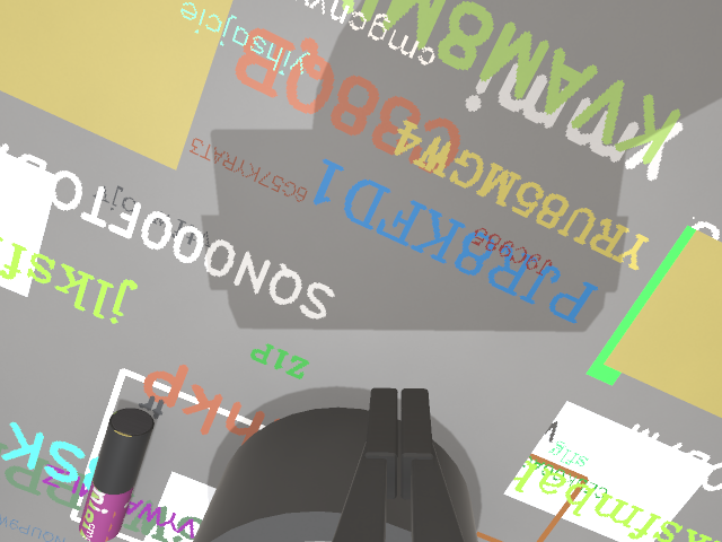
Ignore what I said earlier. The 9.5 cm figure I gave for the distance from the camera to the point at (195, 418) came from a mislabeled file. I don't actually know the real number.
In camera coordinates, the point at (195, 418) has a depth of 19.2 cm.
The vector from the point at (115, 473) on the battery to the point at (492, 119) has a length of 16.7 cm.
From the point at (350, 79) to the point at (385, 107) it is 1.2 cm.
